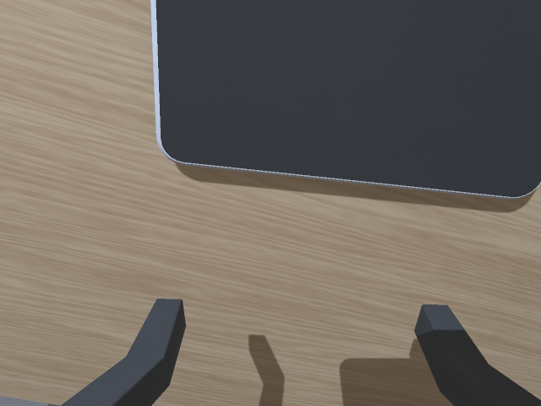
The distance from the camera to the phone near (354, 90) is 0.117 m.
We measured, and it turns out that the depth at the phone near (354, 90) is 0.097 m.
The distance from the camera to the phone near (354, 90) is 0.097 m.
